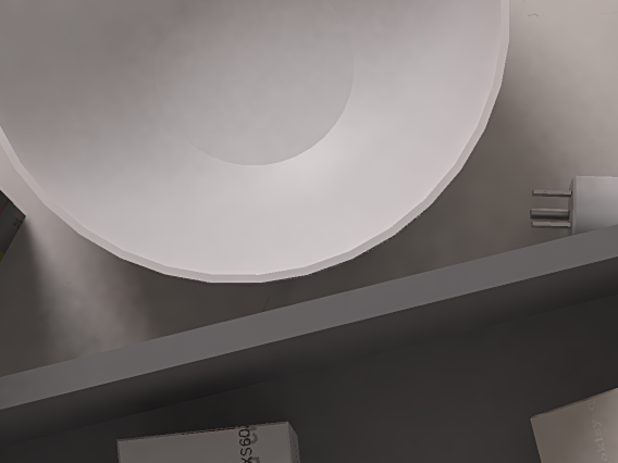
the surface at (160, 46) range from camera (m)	0.925
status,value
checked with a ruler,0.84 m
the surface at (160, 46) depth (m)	0.84
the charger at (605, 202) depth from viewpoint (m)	0.797
